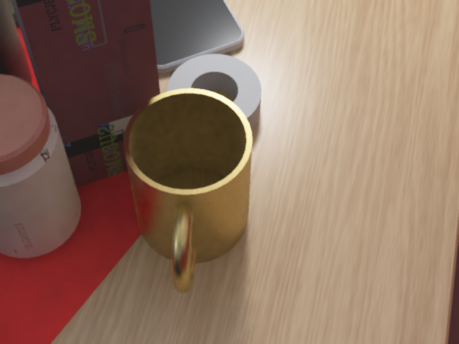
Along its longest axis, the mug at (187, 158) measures 11 centimetres.
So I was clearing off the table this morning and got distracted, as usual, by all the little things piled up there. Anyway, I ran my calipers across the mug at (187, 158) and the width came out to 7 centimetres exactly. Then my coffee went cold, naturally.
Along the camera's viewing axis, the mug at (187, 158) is 53 centimetres out.
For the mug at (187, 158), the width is 7 centimetres.
